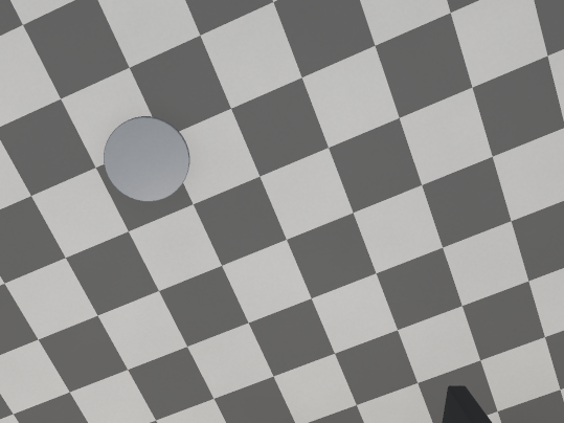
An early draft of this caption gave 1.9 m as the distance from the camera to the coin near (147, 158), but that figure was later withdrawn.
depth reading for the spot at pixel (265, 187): 0.14 m
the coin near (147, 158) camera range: 0.13 m
